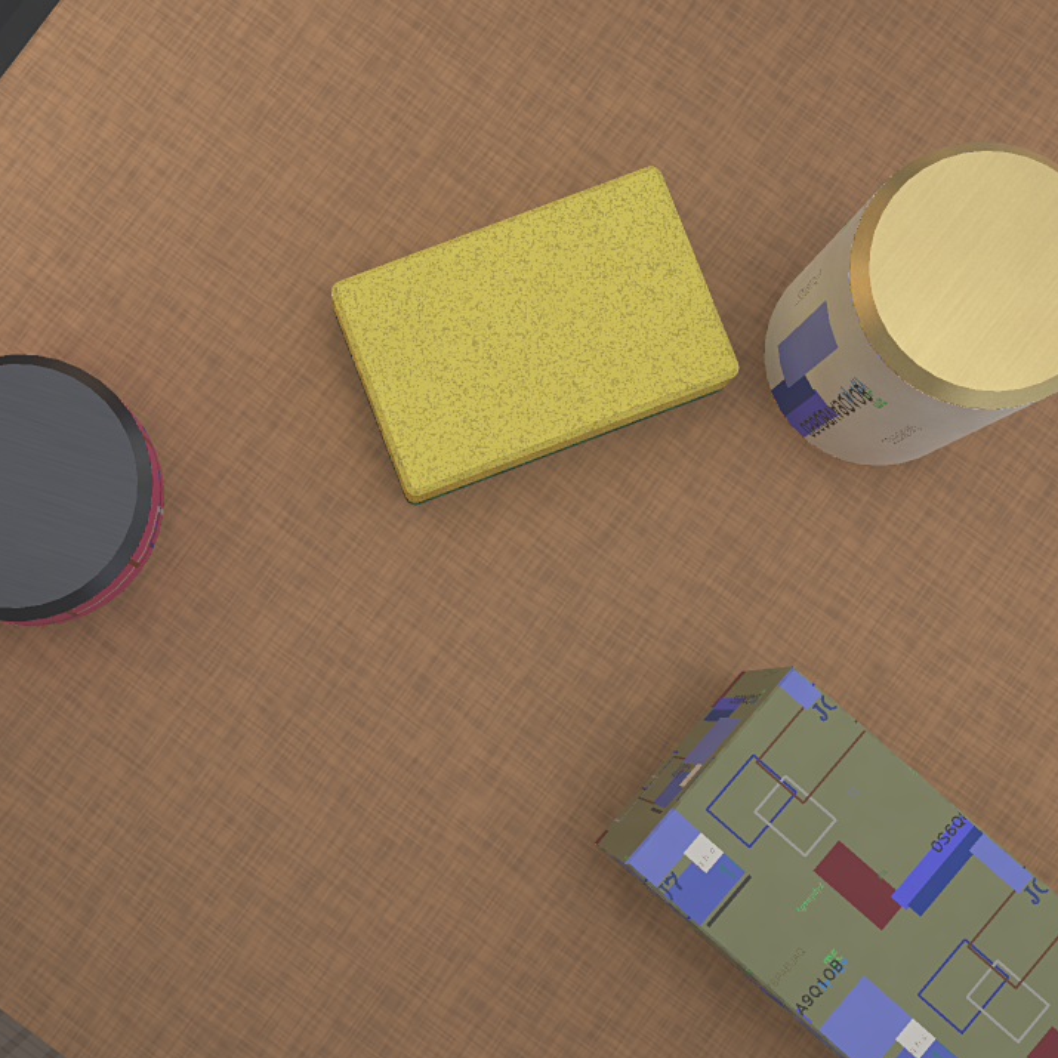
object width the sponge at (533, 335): 0.076 meters.
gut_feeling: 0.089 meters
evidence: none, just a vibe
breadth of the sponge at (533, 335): 0.076 meters.
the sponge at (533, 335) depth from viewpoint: 0.515 meters.
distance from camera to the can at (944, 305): 0.431 meters.
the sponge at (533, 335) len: 0.114 meters.
